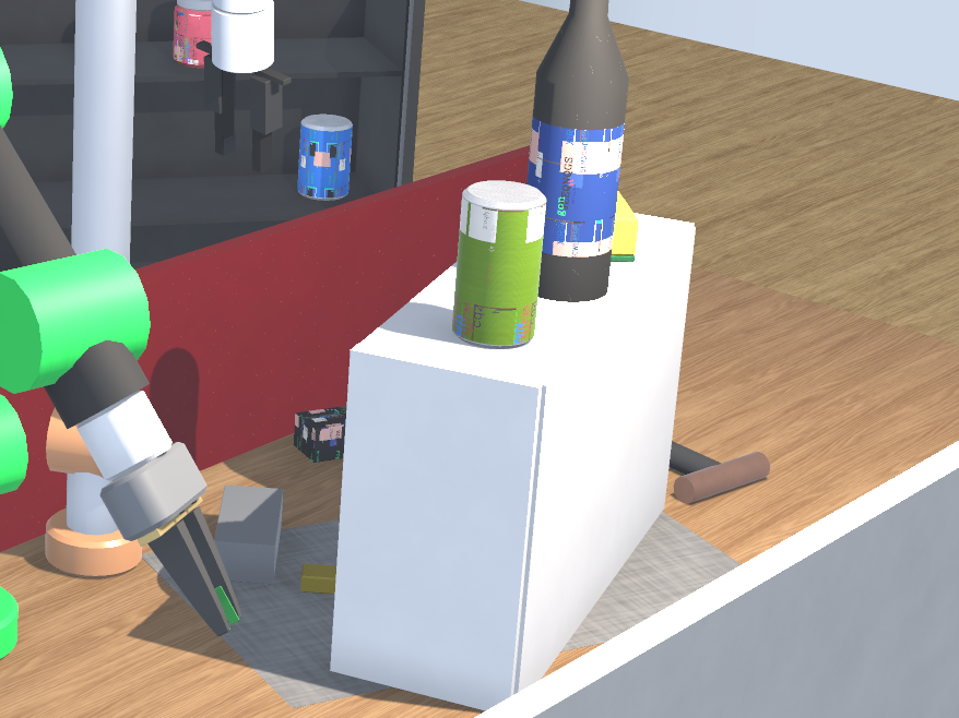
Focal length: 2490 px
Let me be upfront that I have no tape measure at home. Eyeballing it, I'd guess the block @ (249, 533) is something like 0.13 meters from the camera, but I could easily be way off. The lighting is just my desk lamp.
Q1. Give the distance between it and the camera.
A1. The block @ (249, 533) sits about 2.21 meters away.

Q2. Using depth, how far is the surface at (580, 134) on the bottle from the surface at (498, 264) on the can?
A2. About 0.16 meters.

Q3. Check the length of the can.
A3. 0.13 meters end to end.

